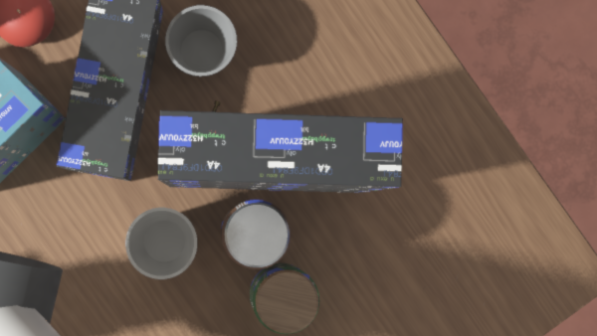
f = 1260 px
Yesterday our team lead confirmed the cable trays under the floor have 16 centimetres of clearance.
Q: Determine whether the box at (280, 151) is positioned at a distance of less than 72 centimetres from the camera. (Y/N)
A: N
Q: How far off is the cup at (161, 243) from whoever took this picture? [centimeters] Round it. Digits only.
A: 127
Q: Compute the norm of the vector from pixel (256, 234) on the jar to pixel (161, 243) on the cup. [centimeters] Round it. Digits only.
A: 17
